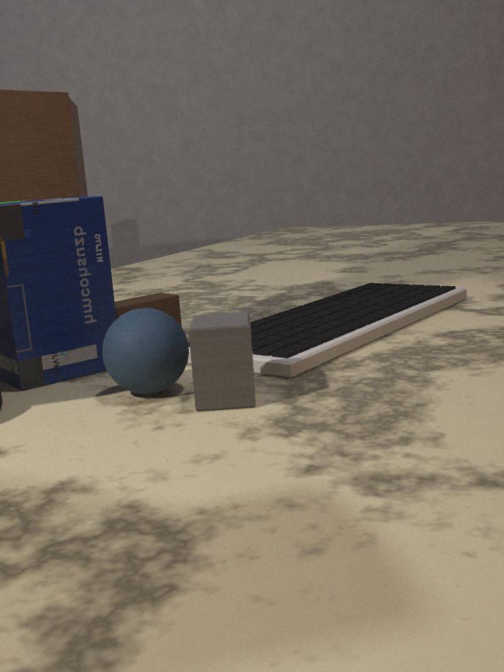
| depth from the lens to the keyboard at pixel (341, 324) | 28.1 in |
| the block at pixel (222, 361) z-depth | 20.9 in |
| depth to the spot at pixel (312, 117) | 160.4 in |
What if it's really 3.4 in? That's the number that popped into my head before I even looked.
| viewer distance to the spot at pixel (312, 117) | 160.4 in |
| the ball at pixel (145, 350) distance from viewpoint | 21.9 in |
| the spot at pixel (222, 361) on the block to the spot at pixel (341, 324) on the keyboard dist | 8.4 in |
